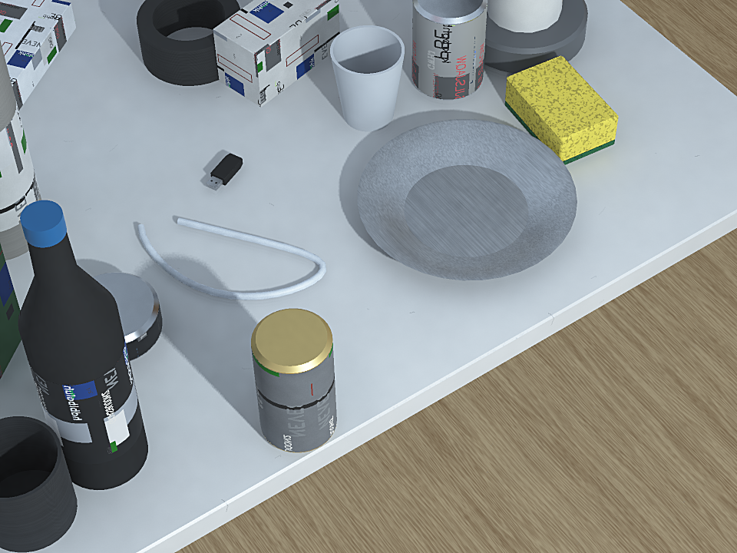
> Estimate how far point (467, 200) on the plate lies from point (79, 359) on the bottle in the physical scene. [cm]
It's about 47.9 cm.
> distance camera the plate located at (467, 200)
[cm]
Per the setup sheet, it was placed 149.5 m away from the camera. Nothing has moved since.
149.5 m can't be right. It looks like about 149.5 cm.
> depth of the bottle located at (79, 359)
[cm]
The camera is 115.8 cm from the bottle located at (79, 359).
